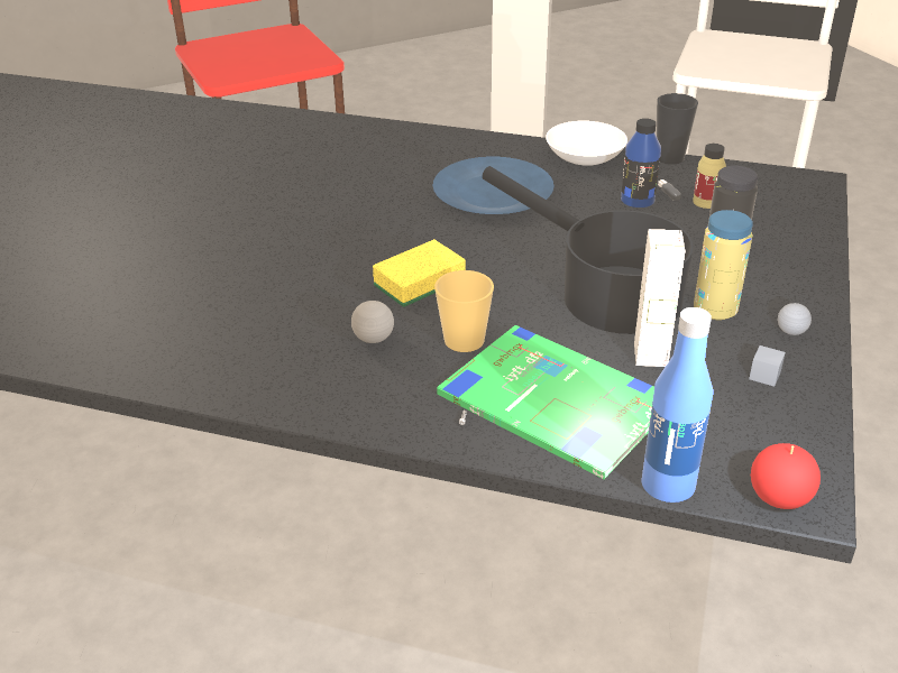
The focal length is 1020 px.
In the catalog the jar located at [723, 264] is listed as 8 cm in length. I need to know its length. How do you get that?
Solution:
True size = 8.0 cm, as given
There's nothing to calculate: the length is 8.0 cm.
